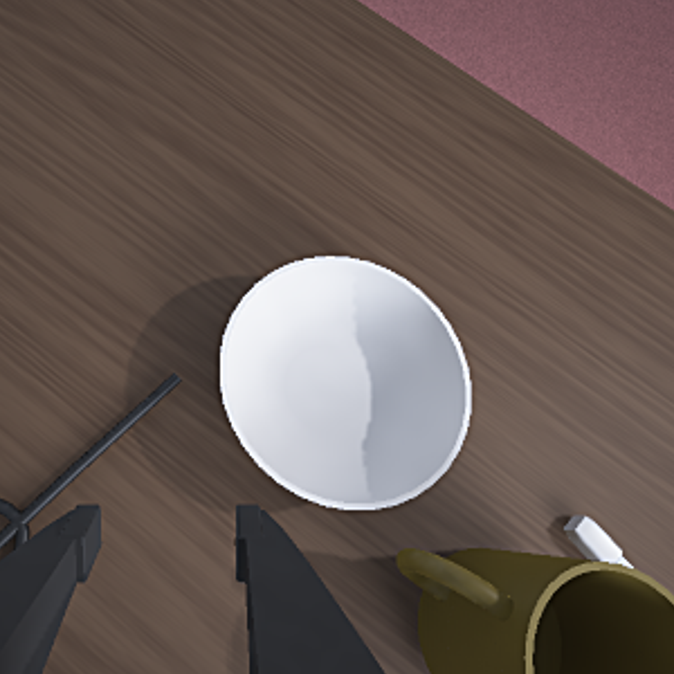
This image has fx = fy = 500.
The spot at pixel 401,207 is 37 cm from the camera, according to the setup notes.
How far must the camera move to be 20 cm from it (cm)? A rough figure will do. 17
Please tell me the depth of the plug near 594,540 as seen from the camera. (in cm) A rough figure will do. 32
